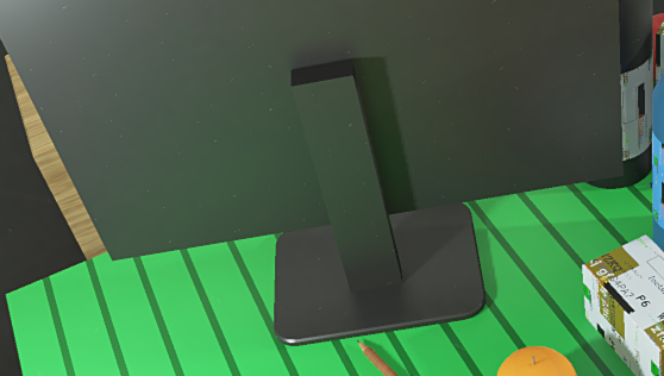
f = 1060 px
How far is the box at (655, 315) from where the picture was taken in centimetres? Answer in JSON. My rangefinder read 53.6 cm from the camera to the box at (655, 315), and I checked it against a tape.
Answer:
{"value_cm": 53.6}
